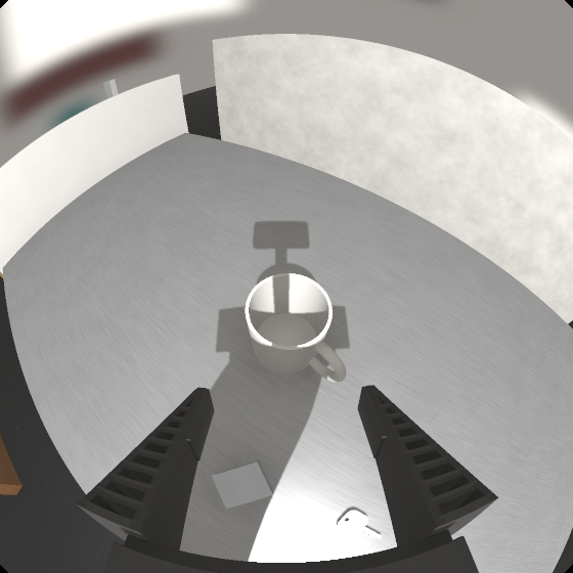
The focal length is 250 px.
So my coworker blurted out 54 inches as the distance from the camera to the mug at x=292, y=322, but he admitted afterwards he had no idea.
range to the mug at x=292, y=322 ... 11 inches
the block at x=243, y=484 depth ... 6.6 inches
